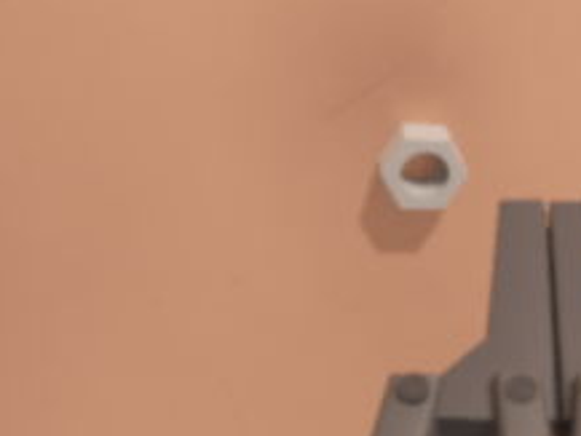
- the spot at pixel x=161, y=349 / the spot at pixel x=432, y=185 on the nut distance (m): 0.1
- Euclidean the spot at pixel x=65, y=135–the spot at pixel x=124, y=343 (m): 0.069
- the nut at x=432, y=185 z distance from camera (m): 0.19
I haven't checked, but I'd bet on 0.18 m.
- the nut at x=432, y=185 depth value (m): 0.19
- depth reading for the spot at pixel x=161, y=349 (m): 0.227
